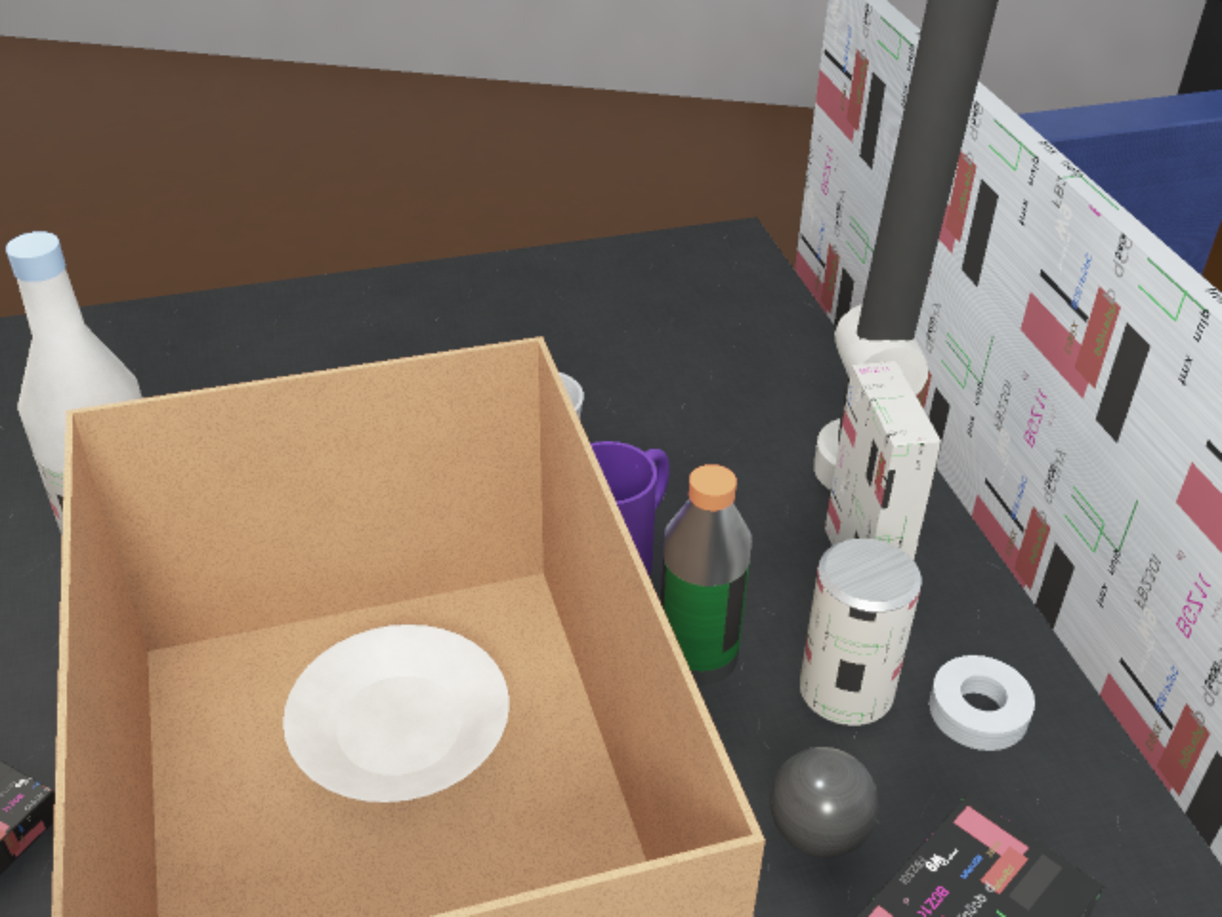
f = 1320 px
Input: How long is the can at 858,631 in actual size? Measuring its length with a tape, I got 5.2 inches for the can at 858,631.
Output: According to the information above, 5.2 inches.
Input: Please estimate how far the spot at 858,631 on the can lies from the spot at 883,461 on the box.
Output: I get 5.1 inches.
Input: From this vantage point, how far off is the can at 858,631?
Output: 33.4 inches.
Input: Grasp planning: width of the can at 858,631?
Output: 2.5 inches wide.
